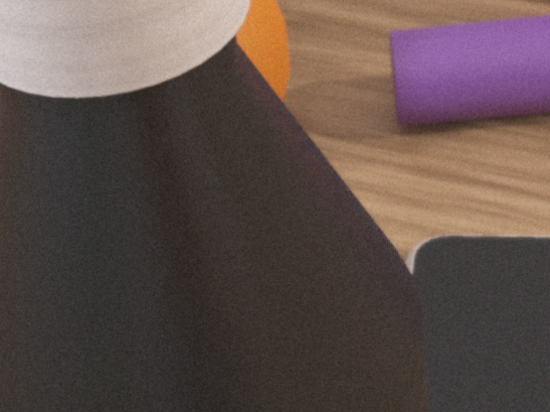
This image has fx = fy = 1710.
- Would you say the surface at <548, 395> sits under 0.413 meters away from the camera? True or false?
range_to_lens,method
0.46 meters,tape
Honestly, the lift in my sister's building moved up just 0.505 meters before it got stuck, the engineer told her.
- false
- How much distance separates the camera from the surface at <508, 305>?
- 0.488 meters
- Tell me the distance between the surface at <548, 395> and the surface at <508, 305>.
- 0.036 meters
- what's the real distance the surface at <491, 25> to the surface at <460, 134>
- 0.037 meters
